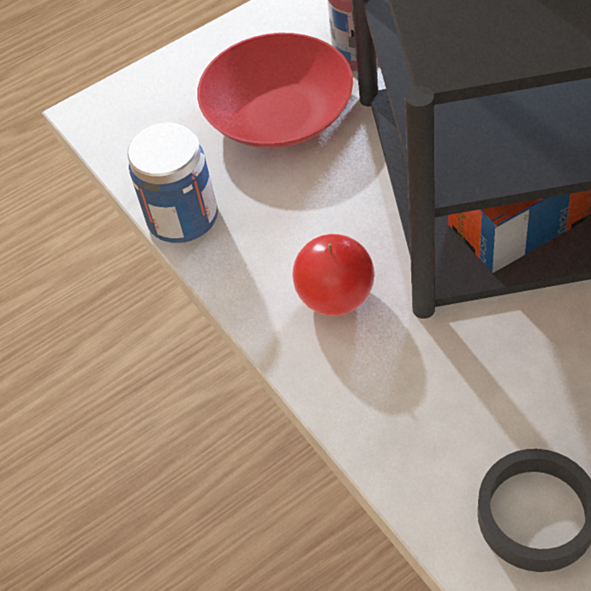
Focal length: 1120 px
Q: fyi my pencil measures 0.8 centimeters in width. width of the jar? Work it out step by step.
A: Distance ≈ 104.3 cm
Edge pixels: (136, 194), (208, 170)
Span in pixels = √((208 − 136)² + (194 − 170)²) = 76 px
Actual span = distance × span in pixels / focal length = 104.3 × 76 / 1120 = 7.1 cm
